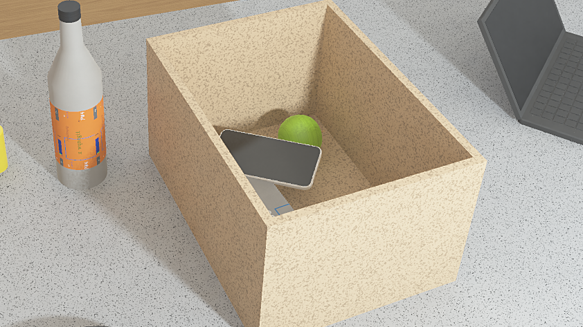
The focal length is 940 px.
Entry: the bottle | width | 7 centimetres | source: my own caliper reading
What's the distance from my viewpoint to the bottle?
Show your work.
Actual size = 7.0 cm (given)
Edges: (49, 96), (101, 92)
Apparent size = √((101 - 49)² + (96 - 92)²) = 52 px
Depth = focal length · actual size / apparent size = 940 · 7.0 / 52 = 126.5 cm
